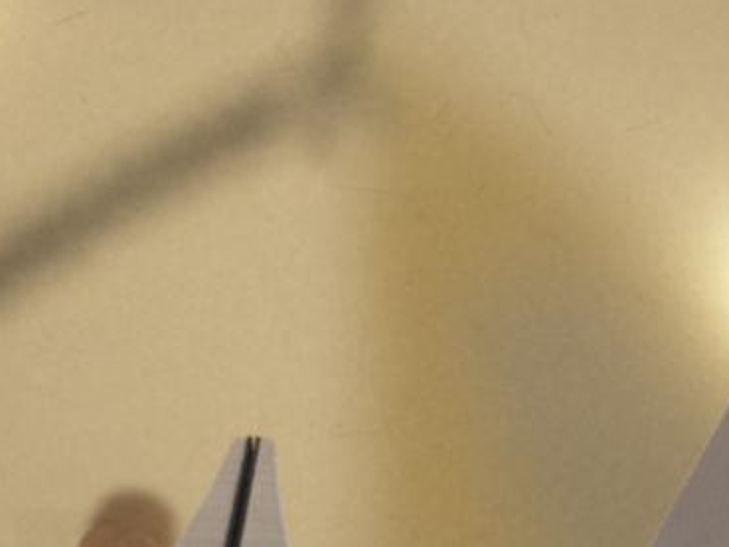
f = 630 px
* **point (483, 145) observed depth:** 8.3 inches
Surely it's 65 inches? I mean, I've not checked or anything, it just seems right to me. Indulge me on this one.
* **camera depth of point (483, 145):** 8.3 inches
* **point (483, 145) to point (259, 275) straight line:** 3.5 inches
